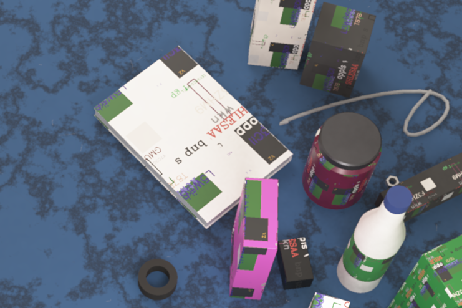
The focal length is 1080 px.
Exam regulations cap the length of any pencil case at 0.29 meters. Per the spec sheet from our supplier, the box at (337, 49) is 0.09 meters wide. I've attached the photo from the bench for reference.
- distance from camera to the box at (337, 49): 1.77 meters
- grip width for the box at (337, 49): 0.09 meters
